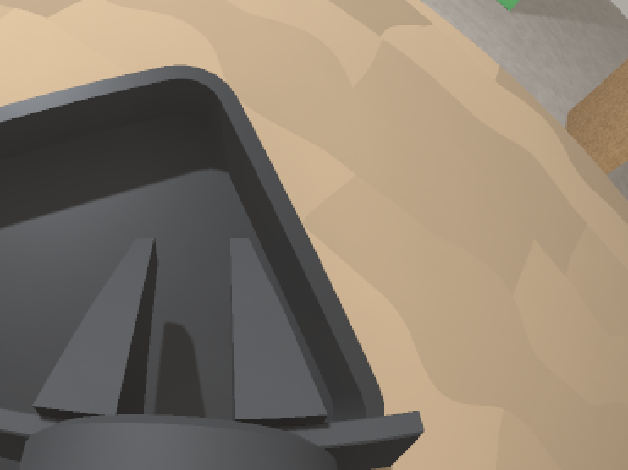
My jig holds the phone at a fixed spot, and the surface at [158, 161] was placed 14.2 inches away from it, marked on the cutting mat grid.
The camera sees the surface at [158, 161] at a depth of 14.2 inches.
